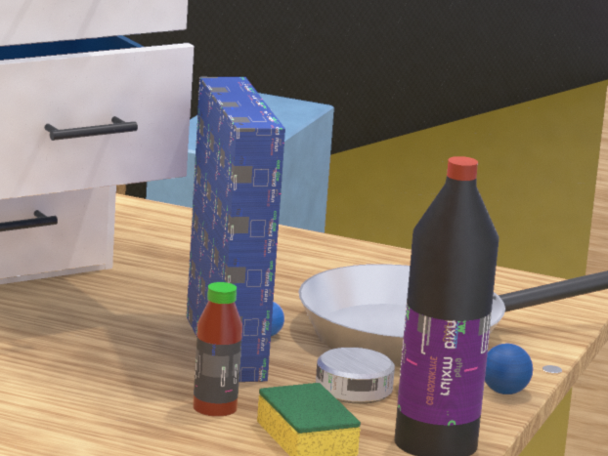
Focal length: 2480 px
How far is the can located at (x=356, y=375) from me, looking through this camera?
2.68 metres
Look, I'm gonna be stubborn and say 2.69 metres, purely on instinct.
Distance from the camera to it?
2.68 metres
